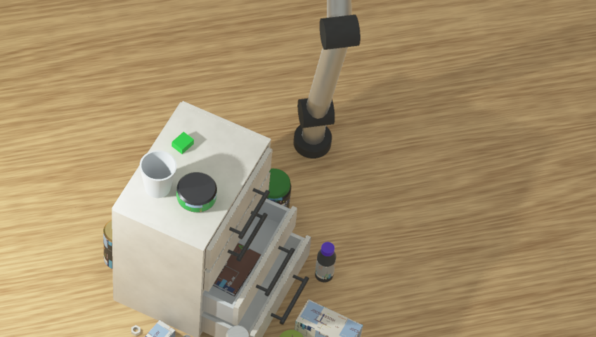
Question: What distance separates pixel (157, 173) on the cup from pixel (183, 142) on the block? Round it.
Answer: 0.1 m or so.

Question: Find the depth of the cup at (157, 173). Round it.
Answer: It's 4.5 m away.

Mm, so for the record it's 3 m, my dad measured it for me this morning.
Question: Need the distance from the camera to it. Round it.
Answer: The depth is 3 m.

